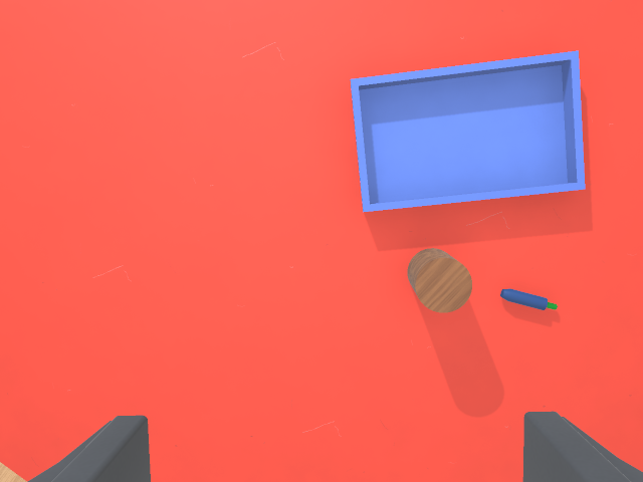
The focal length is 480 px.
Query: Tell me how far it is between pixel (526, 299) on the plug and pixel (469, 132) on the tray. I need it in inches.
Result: 6.3 inches
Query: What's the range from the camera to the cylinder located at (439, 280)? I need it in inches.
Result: 15.3 inches
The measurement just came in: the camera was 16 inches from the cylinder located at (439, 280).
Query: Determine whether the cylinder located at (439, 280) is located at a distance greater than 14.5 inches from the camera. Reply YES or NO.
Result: YES
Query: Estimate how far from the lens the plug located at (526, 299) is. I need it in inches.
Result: 17.9 inches
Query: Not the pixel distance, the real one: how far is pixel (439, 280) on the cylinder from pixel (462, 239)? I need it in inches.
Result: 3 inches
